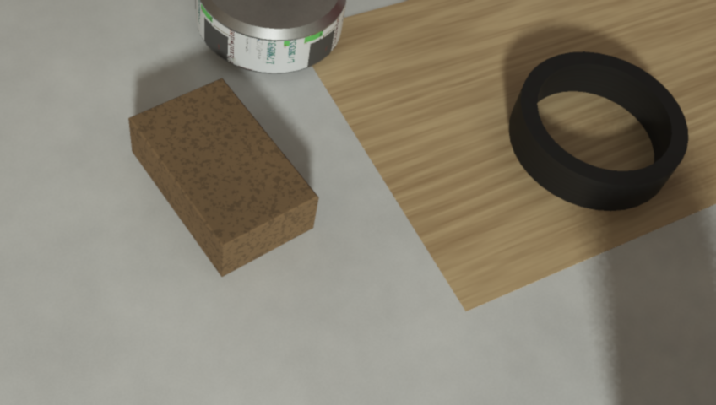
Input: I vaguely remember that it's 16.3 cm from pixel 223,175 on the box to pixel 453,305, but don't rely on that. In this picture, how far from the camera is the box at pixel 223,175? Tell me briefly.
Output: 42.8 cm, roughly.
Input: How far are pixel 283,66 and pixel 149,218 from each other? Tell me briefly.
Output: Estimated: 11.7 cm.
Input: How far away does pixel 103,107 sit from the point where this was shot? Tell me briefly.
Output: Maybe 47.7 cm.
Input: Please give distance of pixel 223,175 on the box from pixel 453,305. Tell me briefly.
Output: Roughly 12.8 cm in a straight line.
